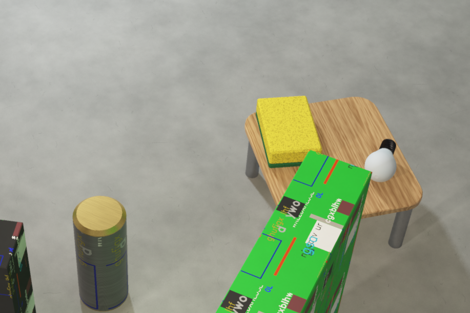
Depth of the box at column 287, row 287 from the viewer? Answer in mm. 731 millimetres
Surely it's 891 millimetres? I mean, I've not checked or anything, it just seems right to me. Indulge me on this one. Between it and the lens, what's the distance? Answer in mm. 731 millimetres
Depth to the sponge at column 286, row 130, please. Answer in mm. 1095 millimetres
